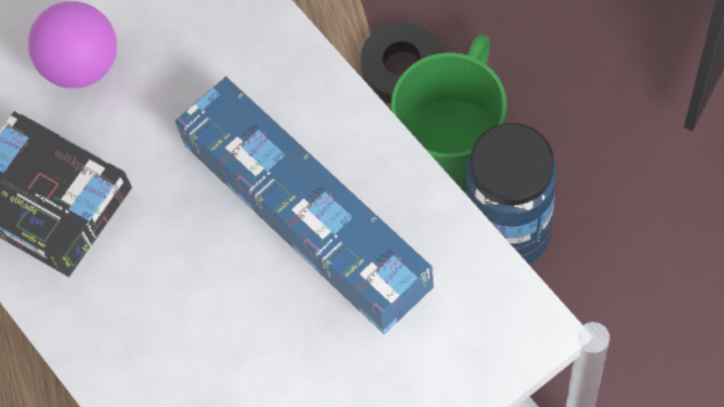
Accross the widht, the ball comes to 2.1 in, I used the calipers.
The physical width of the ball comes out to 2.1 in.
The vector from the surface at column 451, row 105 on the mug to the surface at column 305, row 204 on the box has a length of 15.4 in.
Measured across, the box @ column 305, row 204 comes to 1.9 in.
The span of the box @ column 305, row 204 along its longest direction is 7.3 in.
